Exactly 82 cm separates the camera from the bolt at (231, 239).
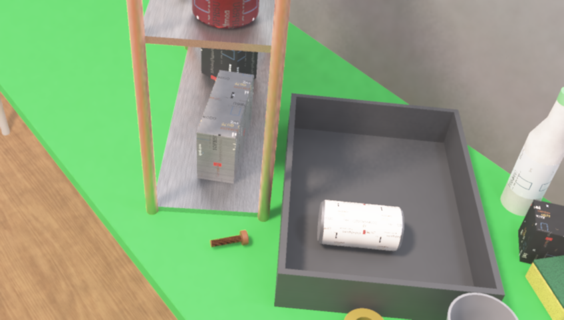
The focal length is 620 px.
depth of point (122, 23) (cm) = 121.8
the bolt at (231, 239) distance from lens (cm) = 82
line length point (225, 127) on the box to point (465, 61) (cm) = 58.5
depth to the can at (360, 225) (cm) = 80.3
